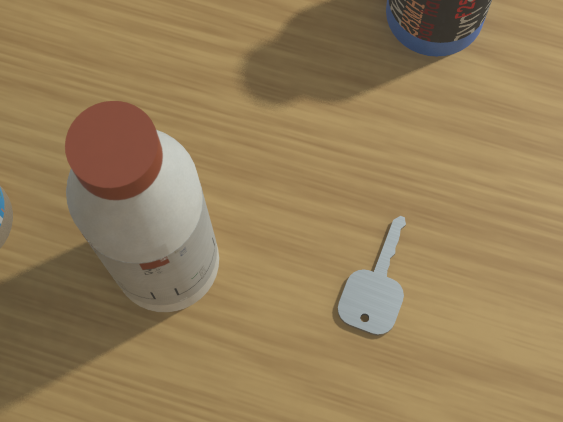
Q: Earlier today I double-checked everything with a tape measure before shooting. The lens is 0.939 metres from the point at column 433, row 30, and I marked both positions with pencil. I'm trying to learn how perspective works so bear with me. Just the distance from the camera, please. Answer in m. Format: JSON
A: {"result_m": 0.939}
